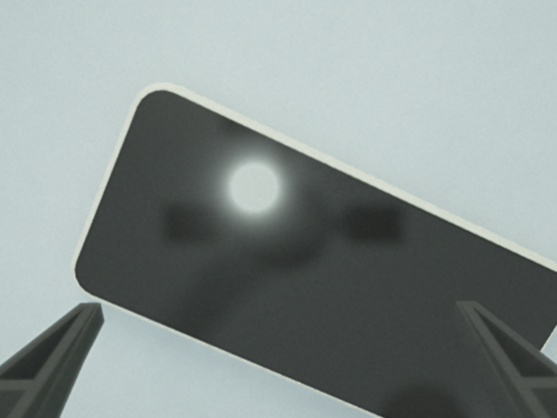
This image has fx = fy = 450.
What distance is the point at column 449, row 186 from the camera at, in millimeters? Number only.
134
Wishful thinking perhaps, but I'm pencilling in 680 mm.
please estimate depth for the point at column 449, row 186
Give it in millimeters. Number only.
134
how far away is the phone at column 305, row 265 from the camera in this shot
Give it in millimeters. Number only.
131
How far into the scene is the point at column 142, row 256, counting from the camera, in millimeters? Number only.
131
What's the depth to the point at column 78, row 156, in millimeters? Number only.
134
